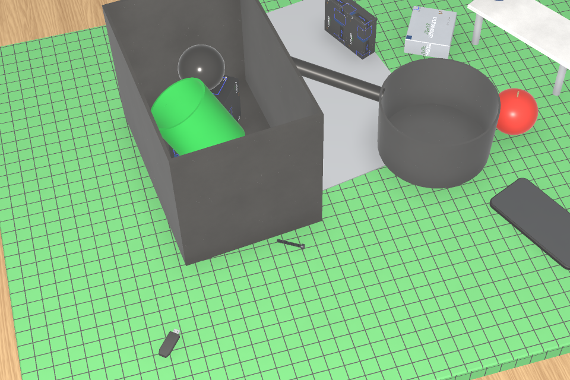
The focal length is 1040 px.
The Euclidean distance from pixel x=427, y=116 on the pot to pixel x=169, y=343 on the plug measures 2 feet.
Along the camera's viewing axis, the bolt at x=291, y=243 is 5 feet out.
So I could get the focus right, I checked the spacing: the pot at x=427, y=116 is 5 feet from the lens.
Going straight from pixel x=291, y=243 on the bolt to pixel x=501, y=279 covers 1 foot.
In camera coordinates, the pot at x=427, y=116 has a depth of 5 feet.
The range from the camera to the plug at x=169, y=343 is 4 feet.
